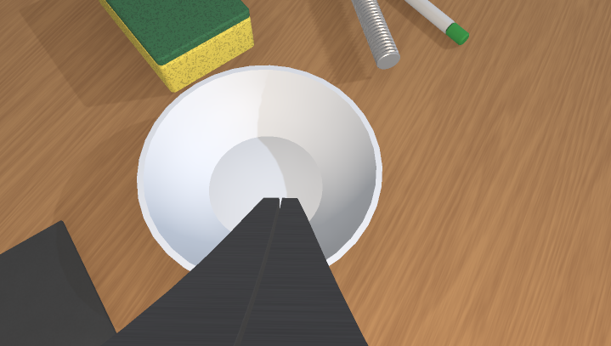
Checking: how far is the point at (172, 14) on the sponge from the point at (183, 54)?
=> 1.1 inches
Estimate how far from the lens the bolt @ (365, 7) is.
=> 10.3 inches
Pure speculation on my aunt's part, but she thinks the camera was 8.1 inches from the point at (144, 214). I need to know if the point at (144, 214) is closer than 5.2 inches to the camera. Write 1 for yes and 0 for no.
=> 0
